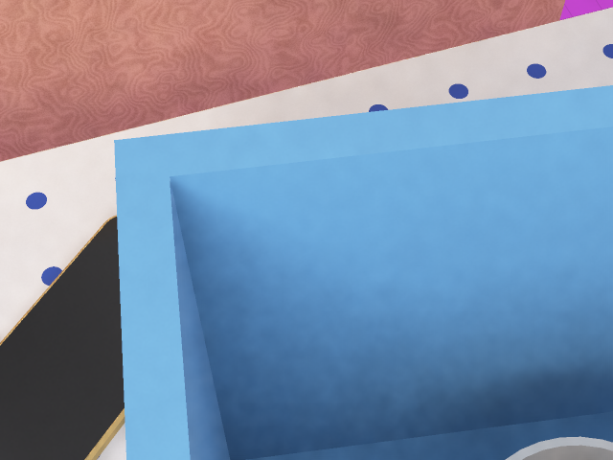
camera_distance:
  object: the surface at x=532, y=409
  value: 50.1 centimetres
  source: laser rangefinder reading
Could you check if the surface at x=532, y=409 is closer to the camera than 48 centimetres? No
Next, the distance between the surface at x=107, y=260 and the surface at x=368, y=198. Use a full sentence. Between the surface at x=107, y=260 and the surface at x=368, y=198, the distance is 27.7 centimetres.
